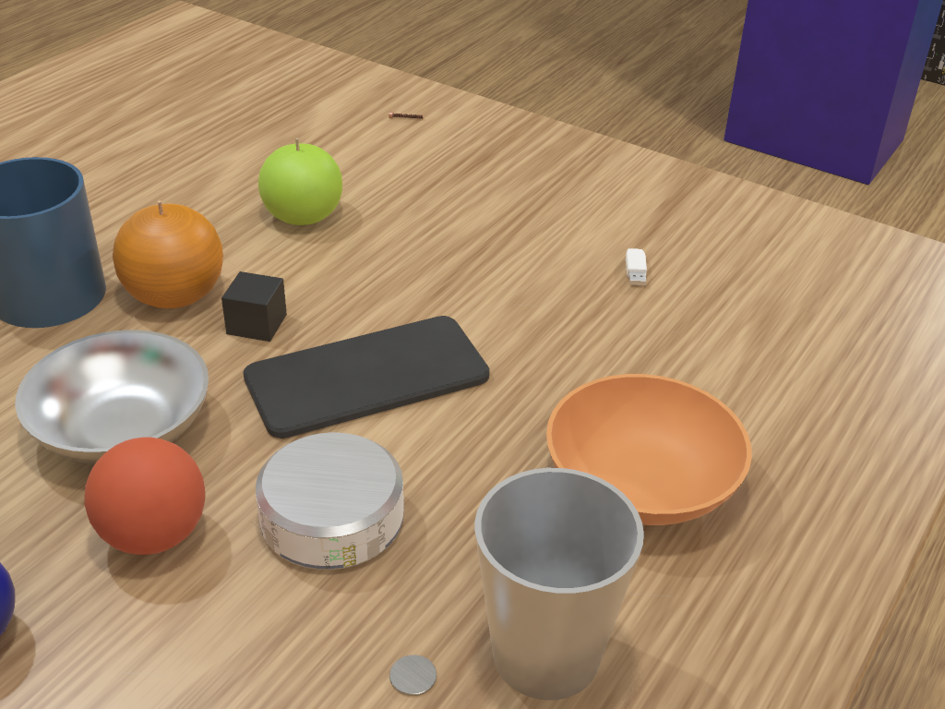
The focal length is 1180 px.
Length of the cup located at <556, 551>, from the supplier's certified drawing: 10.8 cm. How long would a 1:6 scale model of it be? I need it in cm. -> 1.8 centimeters
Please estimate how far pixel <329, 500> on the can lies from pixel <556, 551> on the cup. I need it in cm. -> 12.4 centimeters
